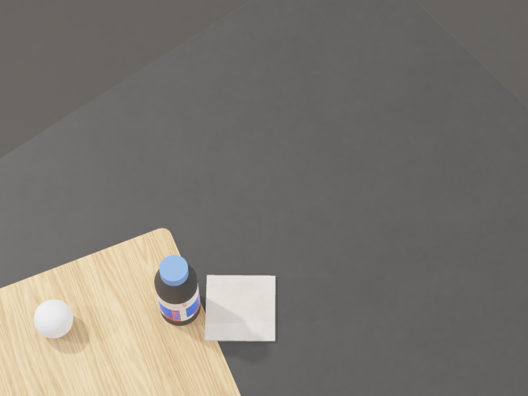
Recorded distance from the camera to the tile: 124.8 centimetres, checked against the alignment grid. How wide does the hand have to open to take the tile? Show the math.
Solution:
Depth = 124.8 cm (as stated)
Endpoints: (205, 308), (275, 308)
Size in pixels = 275 - 205 = 70 px
Focal length ≈ 1100 px
Physical size = depth * size in pixels / focal length = 124.8 * 70 / 1100 = 7.9 cm
